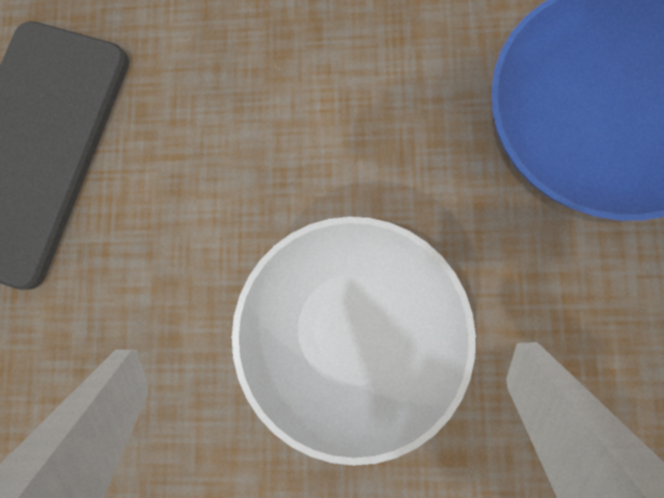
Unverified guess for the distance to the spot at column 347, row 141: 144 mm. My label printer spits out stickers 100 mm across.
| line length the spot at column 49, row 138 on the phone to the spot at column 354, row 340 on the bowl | 220 mm |
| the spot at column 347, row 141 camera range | 229 mm |
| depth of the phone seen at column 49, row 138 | 232 mm |
